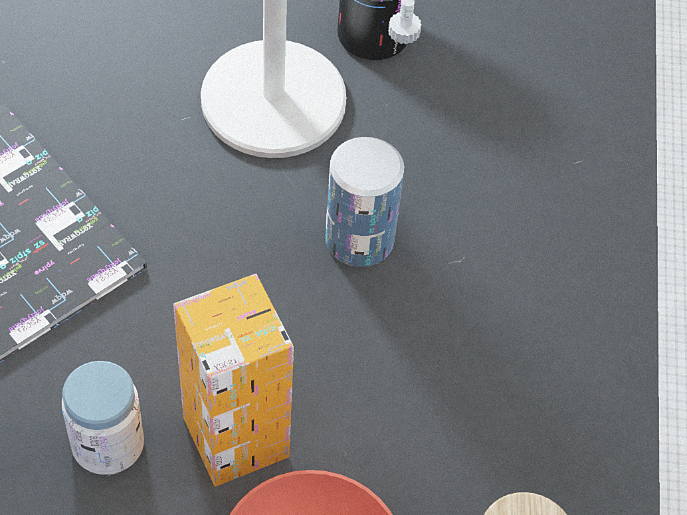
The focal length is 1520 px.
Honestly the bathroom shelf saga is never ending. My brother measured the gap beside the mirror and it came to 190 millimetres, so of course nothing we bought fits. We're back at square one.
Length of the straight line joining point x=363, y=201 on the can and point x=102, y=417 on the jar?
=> Estimated: 300 millimetres.
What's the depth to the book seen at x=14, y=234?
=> 1417 millimetres.
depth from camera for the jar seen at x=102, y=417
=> Roughly 1221 millimetres from the viewpoint.
